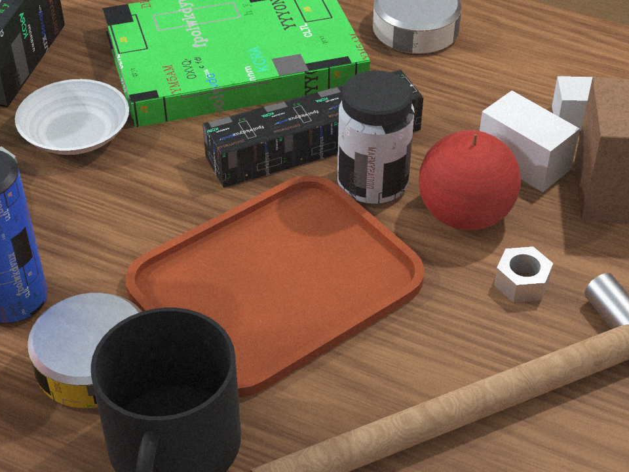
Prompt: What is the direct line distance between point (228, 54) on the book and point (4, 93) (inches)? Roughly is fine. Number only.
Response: 8

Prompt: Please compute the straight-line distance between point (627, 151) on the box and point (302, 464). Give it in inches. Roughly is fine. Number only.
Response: 14

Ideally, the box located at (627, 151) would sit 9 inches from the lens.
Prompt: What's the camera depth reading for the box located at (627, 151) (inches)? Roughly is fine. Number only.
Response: 35

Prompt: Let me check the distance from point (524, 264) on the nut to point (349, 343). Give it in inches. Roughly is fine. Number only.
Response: 6

